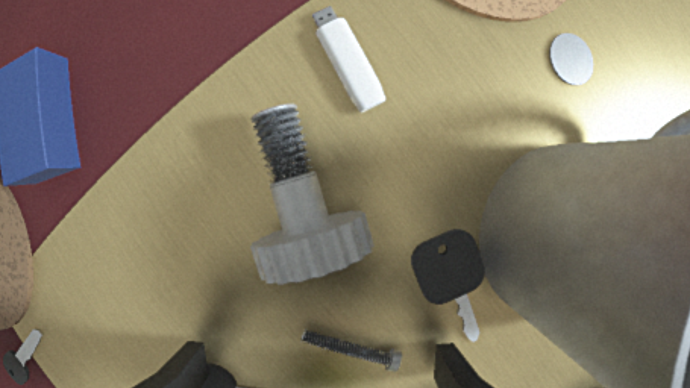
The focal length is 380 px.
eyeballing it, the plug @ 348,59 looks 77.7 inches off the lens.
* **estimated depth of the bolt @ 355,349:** 5.5 inches.
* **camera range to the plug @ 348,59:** 5.1 inches.
